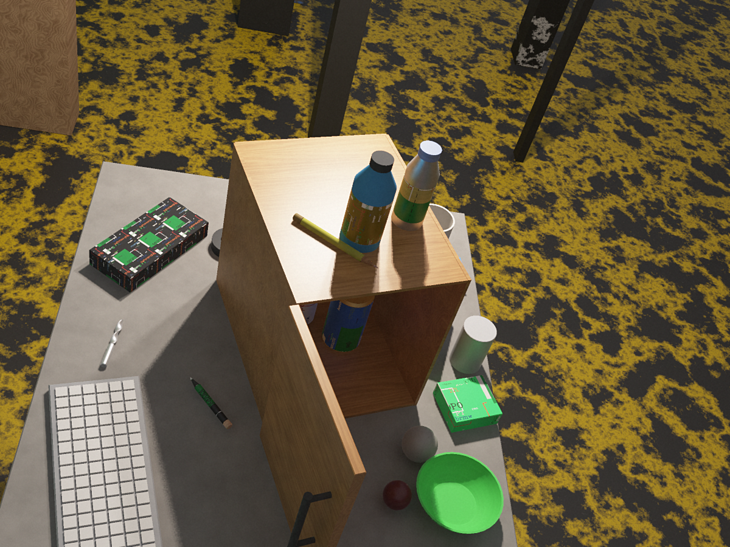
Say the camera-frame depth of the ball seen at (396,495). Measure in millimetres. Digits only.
1216
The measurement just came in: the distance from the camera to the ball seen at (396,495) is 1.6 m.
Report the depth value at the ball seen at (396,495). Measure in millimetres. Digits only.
1600
